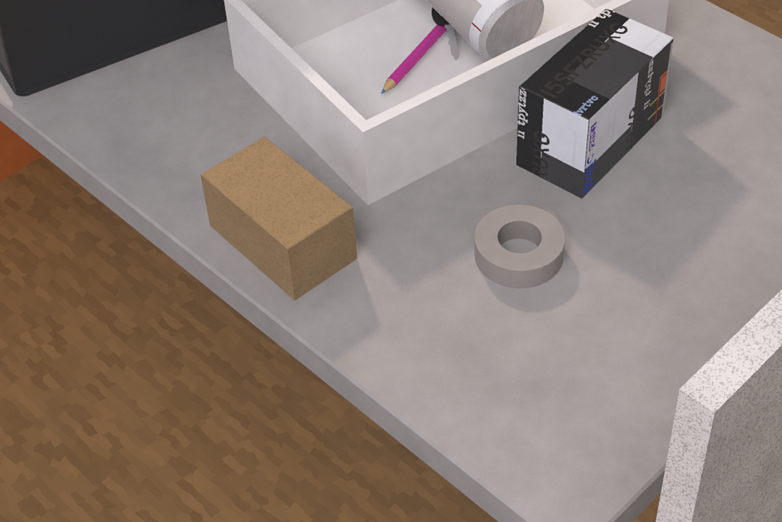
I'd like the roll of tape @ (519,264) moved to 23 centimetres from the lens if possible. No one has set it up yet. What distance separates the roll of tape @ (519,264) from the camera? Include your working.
Physical span ≈ 6.4 cm
Edge pixels: (474, 246), (564, 246)
Span in the image = 564 - 474 = 90 px
Focal length ≈ 1400 px
Depth = focal length · physical span / span in the image = 1400 · 6.4 / 90 = 99.6 cm
